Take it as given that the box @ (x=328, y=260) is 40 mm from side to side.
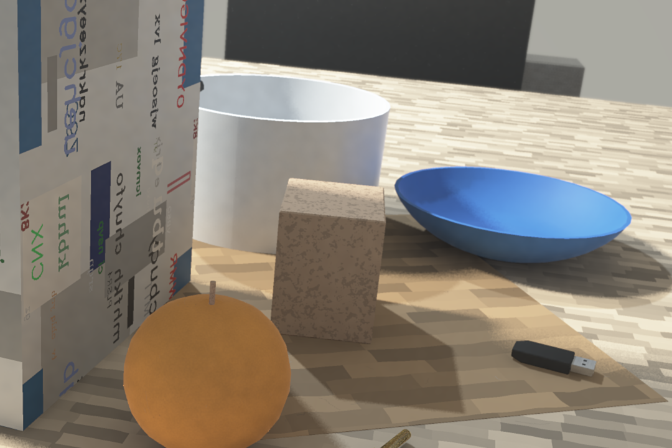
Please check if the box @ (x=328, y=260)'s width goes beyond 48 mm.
no
